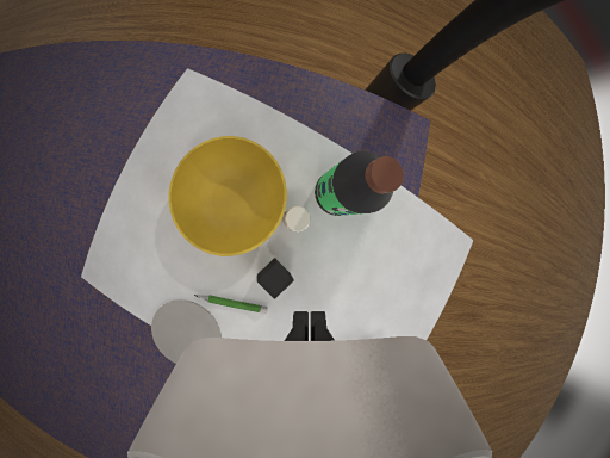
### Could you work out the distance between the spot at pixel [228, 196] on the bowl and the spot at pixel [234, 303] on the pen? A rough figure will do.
14 cm

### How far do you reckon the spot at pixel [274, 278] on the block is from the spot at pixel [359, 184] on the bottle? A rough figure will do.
14 cm

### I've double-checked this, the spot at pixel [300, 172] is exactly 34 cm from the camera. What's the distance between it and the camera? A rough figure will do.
34 cm

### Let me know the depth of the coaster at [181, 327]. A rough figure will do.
31 cm

